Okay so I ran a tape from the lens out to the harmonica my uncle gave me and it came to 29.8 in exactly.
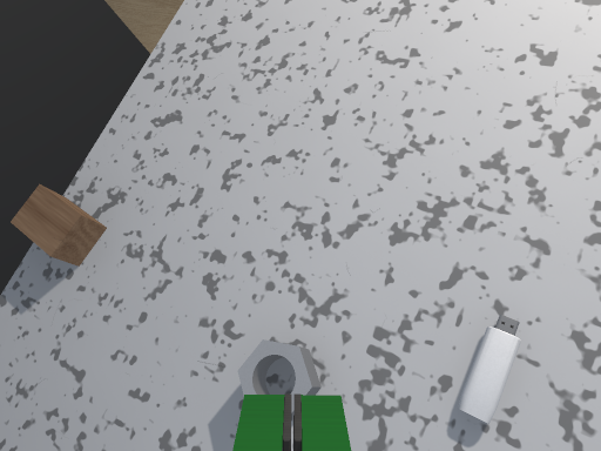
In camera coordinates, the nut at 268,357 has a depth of 8.1 in.
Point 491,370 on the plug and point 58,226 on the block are 9.8 in apart.
